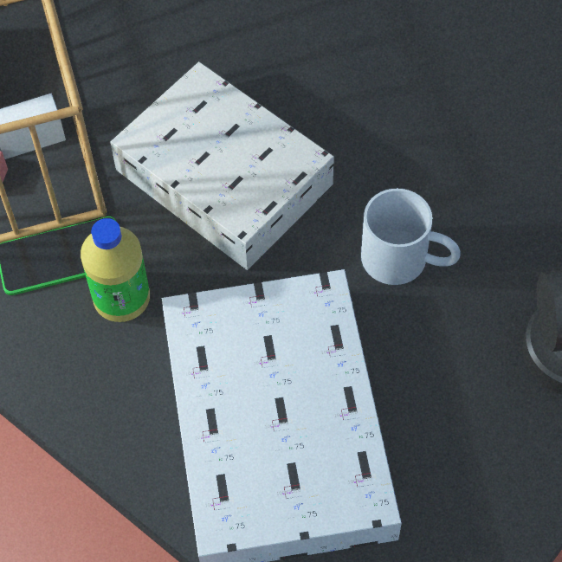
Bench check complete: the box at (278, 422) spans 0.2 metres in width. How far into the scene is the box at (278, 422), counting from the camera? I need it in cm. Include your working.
Physical span ≈ 20.0 cm (your figure)
Opposite edges: (181, 435), (374, 403)
Span in pixels = √((374 − 181)² + (435 − 403)²) = 196 px
Focal length ≈ 1390 px
Depth = focal length × physical span / span in pixels = 1390 × 20.0 / 196 = 141.8 cm
